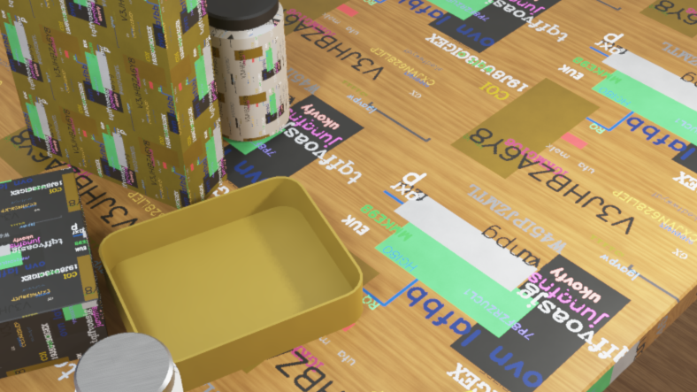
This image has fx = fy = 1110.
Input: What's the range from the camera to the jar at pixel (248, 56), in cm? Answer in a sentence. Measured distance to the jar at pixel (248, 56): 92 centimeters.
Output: The camera is 92 centimeters from the jar at pixel (248, 56).
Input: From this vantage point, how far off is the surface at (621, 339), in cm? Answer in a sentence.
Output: The depth is 82.3 centimeters.
